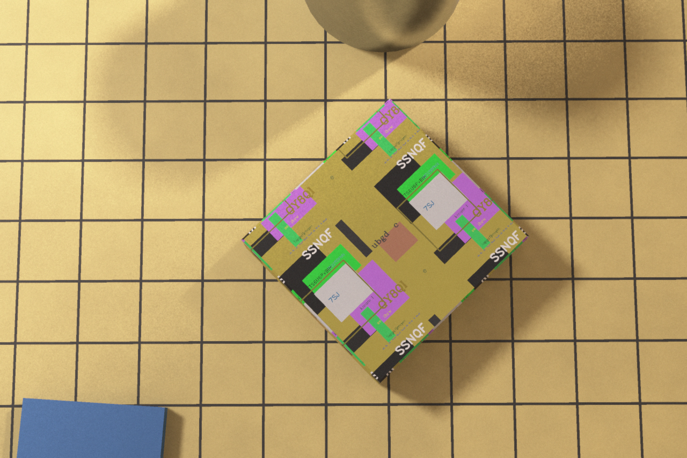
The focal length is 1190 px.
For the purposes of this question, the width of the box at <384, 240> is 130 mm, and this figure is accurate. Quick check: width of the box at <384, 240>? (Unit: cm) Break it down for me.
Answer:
True size = 13.0 cm (from the question)
No estimate is needed, so the answer is 13.0 cm.
